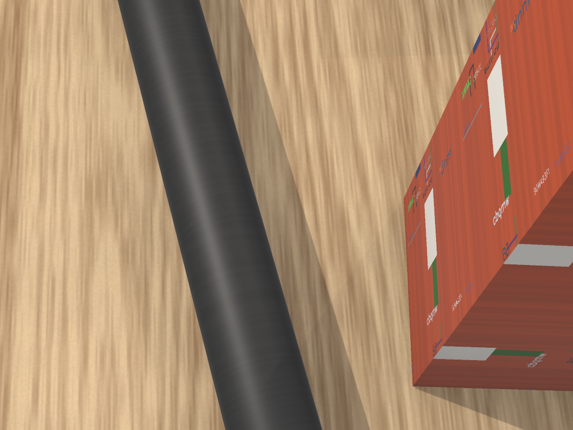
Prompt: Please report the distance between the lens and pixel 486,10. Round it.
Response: 37 cm

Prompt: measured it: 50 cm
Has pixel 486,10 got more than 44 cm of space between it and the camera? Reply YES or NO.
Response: YES

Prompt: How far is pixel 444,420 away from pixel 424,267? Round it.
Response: 6 cm

